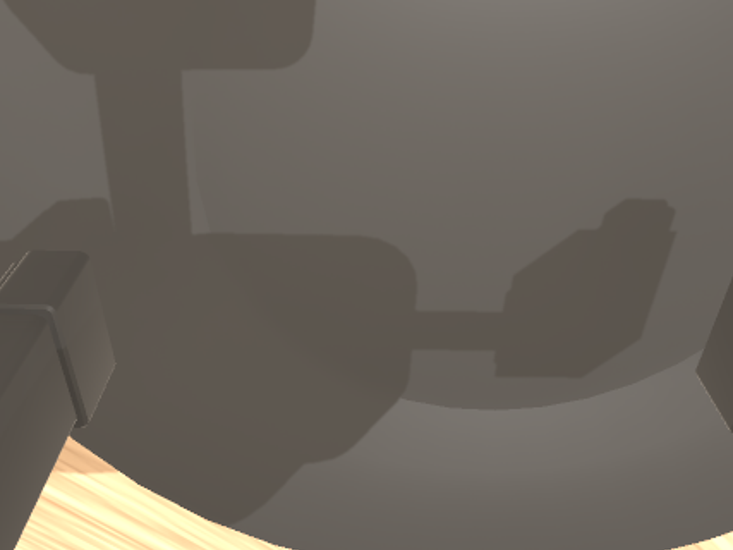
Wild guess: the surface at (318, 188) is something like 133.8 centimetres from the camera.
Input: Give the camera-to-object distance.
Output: 14.1 centimetres
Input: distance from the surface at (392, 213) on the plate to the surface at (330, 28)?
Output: 4.1 centimetres
